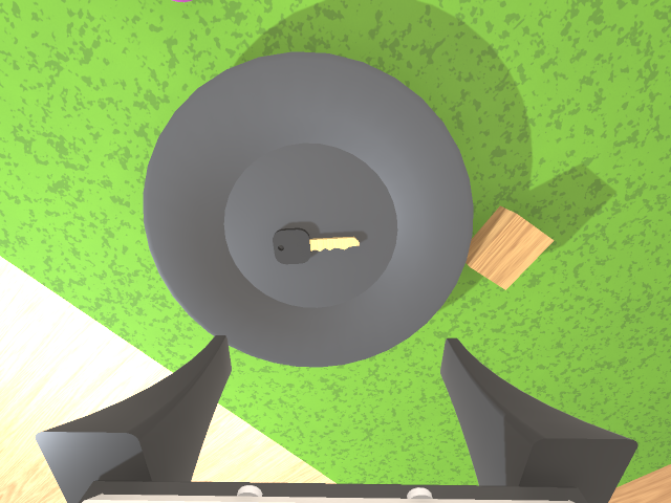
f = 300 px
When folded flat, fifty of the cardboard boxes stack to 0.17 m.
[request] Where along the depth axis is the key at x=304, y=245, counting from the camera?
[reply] Looks like 0.199 m.
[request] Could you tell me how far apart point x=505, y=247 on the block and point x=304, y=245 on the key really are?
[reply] Roughly 0.127 m in a straight line.
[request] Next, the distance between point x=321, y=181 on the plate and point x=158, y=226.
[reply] My estimate is 0.103 m.
